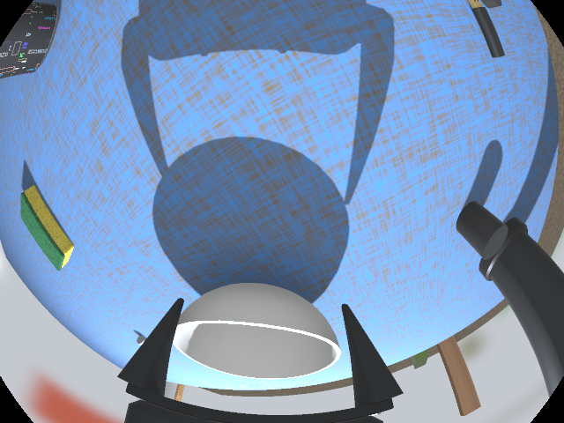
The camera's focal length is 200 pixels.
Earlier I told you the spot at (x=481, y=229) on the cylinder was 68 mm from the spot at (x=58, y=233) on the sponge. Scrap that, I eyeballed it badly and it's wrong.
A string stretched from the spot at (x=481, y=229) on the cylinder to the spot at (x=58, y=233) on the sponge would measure 426 mm.
